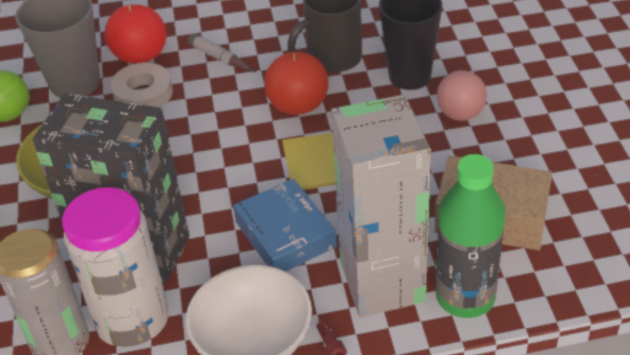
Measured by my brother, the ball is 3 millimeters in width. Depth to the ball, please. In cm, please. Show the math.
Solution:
3 millimeters can't be right, so I'll go by the picture.
Real size: about 5.6 cm
Edges: (444, 113), (480, 77)
Size in the image = sqrt((480 - 444)^2 + (113 - 77)^2) = 51 px
Focal length: about 1000 px
Distance from the camera = focal length * real size / size in the image = 1000 * 5.6 / 51 = 109.8 cm
